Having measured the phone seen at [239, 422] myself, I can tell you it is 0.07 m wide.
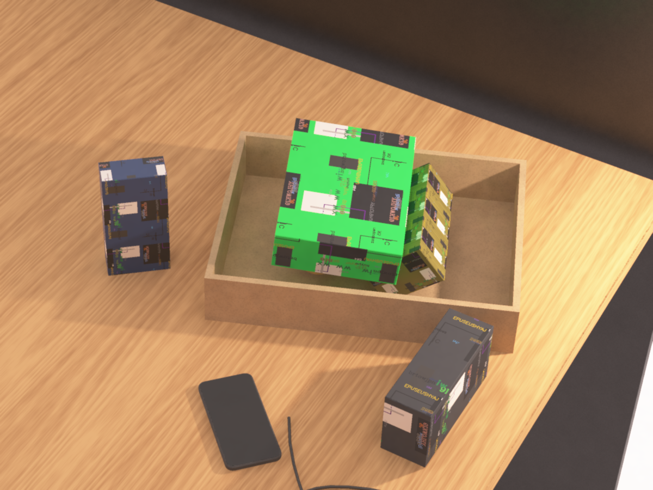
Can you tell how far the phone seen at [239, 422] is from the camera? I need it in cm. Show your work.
True size = 7.0 cm (given)
Opposite edges: (213, 430), (266, 412)
Apparent size = √((266 − 213)² + (430 − 412)²) = 56 px
Focal length ≈ 1680 px
Distance from the camera = focal length × true size / apparent size = 1680 × 7.0 / 56 = 210.0 cm
